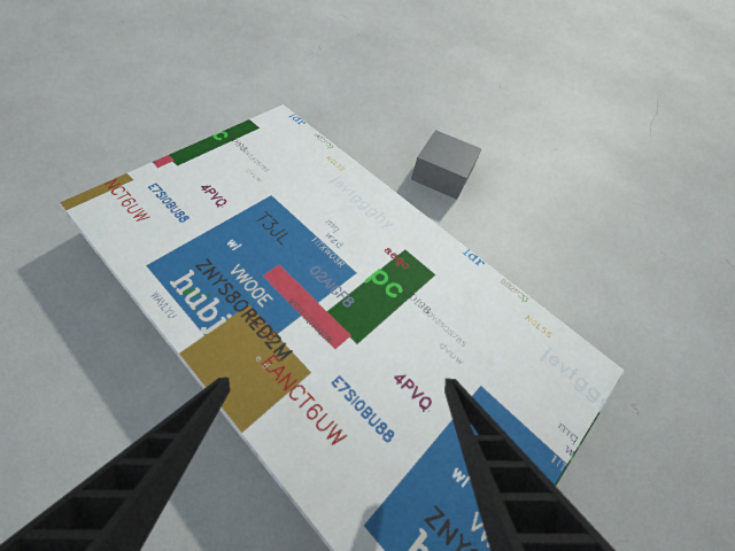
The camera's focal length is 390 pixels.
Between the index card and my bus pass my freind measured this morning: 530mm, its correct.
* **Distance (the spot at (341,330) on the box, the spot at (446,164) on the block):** 116mm
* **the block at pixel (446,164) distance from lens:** 212mm
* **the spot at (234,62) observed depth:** 270mm
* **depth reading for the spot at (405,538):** 114mm
